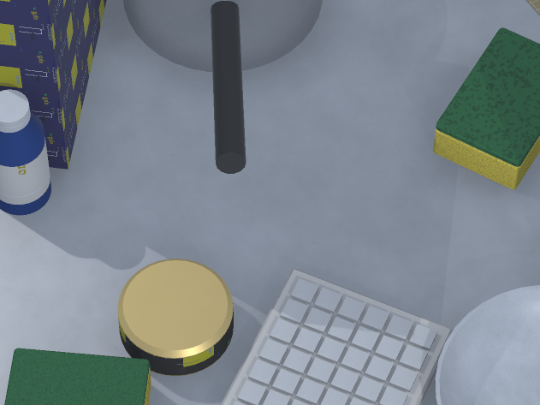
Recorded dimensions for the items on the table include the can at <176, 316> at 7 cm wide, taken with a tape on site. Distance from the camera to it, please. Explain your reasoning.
True size ≈ 7.0 cm, as given
Edge pixels: (118, 317), (233, 317)
Size in the image = 233 - 118 = 115 px
Focal length ≈ 2250 px
Depth = focal length × true size / size in the image = 2250 × 7.0 / 115 = 137.0 cm
